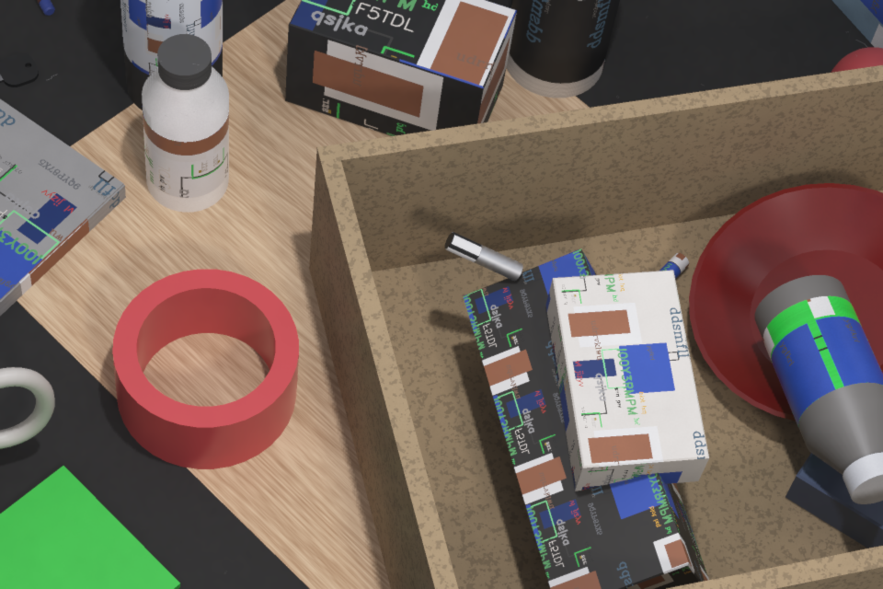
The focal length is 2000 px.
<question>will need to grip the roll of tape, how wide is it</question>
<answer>99 millimetres</answer>
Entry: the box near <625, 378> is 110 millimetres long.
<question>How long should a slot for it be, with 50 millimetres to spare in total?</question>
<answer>160 millimetres</answer>
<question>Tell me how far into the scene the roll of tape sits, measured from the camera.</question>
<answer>1135 millimetres</answer>
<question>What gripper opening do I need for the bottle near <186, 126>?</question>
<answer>48 millimetres</answer>
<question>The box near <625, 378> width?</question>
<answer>69 millimetres</answer>
